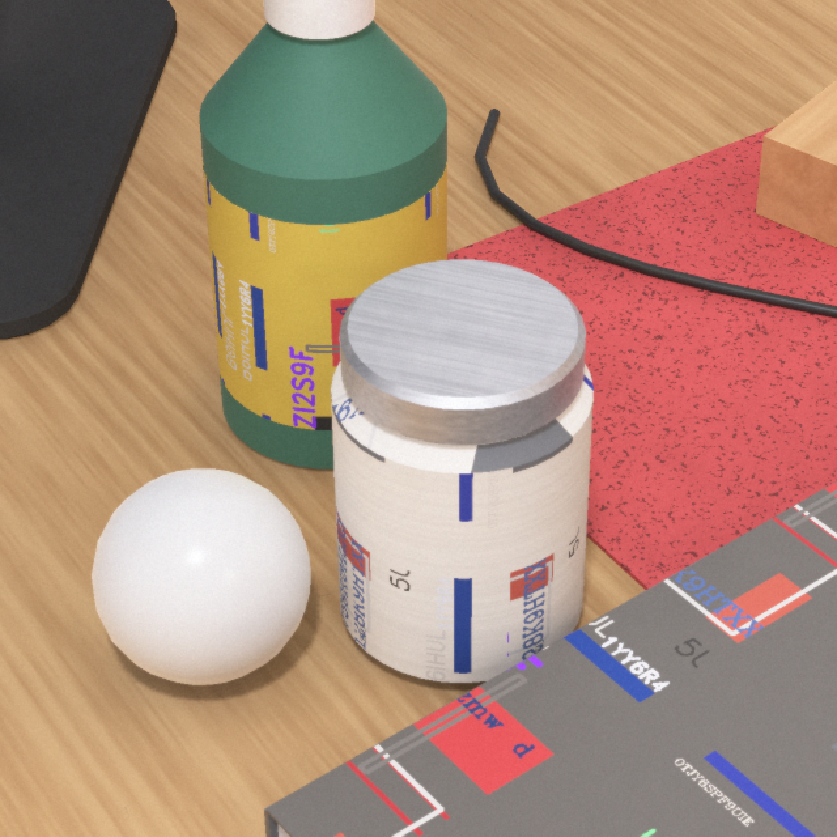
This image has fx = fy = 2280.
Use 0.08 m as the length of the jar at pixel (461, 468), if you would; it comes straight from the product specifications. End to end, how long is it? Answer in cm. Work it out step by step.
True size ≈ 8.0 cm, as given
No estimate is needed, so the answer is 8.0 cm.
